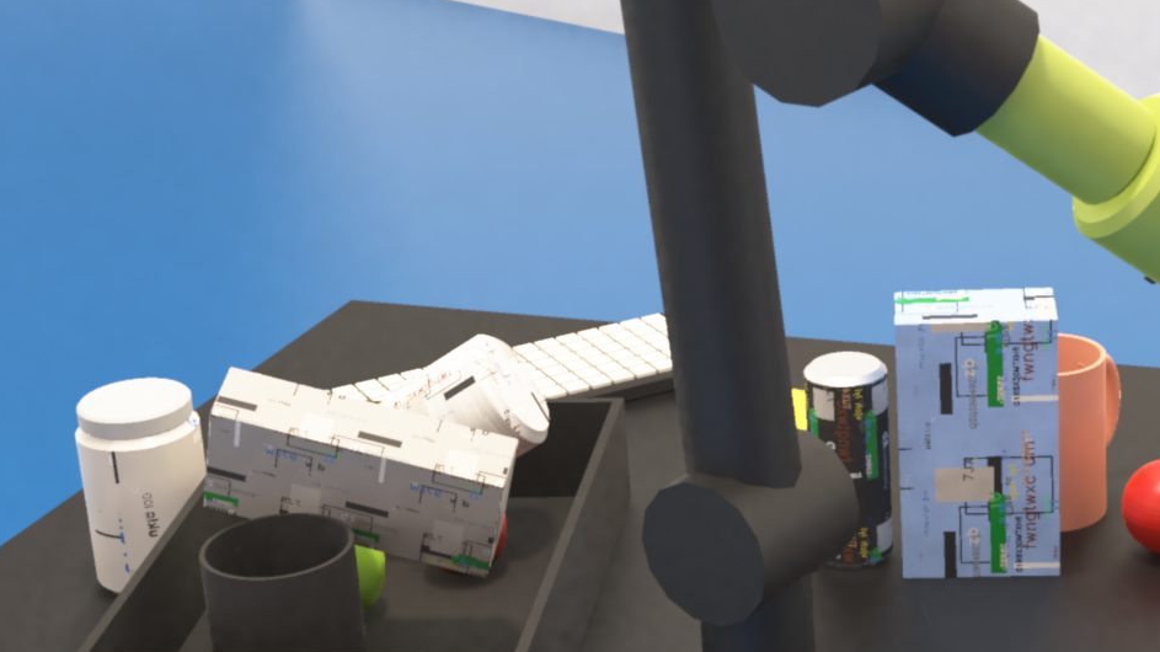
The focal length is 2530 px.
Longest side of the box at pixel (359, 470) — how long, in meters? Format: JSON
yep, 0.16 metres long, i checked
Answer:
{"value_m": 0.16}
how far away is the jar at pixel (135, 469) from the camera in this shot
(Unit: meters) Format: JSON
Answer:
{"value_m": 1.44}
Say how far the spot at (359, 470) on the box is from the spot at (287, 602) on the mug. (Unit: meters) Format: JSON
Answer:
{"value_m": 0.08}
